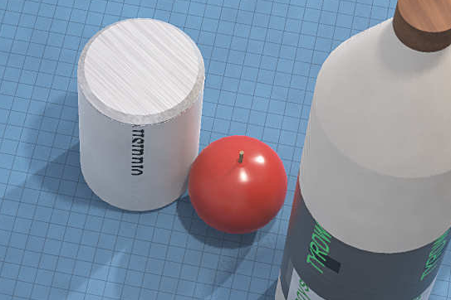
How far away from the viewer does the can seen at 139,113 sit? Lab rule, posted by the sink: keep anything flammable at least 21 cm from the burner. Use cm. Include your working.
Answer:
Physical size ~ 7.1 cm
Edges: (79, 114), (201, 114)
Apparent size = 201 - 79 = 122 px
Focal length ~ 1720 px
Depth = focal length * physical size / apparent size = 1720 * 7.1 / 122 = 100.1 cm
